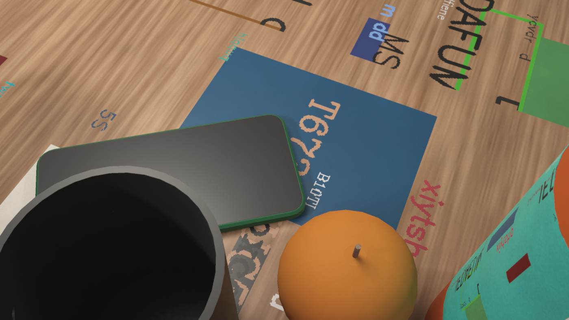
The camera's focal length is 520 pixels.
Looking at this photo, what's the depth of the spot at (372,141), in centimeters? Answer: 33 centimetres from the camera.
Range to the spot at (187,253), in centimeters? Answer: Close to 25 centimetres.
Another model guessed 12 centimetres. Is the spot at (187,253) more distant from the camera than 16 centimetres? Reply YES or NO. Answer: YES
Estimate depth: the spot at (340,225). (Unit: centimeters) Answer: Its depth is about 24 centimetres.
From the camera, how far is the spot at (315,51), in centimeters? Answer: About 37 centimetres.
